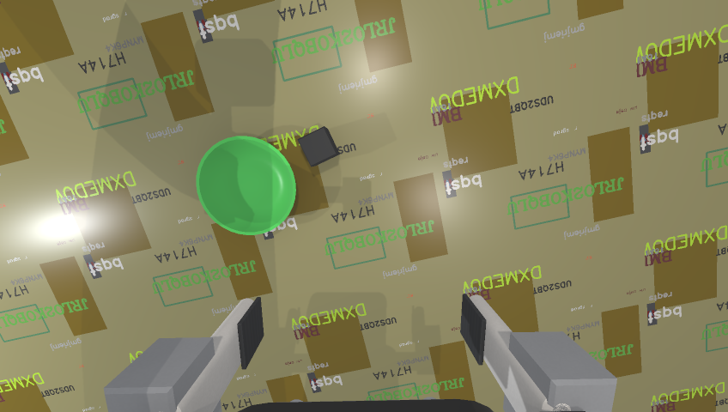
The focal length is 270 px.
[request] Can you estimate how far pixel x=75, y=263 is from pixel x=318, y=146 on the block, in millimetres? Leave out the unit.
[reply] 309
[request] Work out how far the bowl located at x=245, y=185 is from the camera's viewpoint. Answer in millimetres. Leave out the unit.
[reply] 280
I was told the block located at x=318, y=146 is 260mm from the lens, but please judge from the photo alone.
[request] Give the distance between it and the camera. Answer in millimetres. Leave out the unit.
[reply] 249
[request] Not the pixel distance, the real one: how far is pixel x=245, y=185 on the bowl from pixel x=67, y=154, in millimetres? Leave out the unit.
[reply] 186
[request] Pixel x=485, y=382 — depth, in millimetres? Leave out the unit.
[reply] 329
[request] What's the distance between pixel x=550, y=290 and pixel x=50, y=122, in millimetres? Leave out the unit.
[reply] 559
